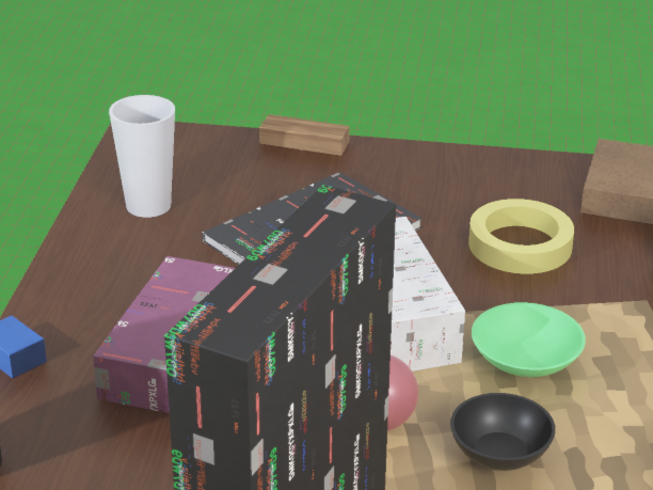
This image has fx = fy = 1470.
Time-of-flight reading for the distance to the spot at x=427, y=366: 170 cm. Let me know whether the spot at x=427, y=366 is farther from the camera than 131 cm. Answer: yes
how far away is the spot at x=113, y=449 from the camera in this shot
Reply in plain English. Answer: Relative to the camera, the spot at x=113, y=449 sits at a depth of 158 cm.
